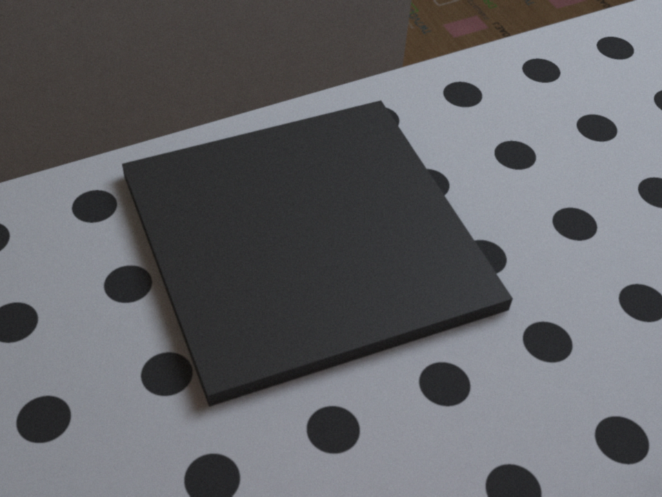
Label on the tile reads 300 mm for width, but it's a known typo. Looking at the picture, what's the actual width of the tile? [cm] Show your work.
Distance: about 26.7 cm
Edges: (164, 285), (444, 195)
Span in the image = sqrt((444 - 164)^2 + (285 - 195)^2) = 294 px
Focal length: about 910 px
Real span = distance * span in the image / focal length = 26.7 * 294 / 910 = 8.6 cm
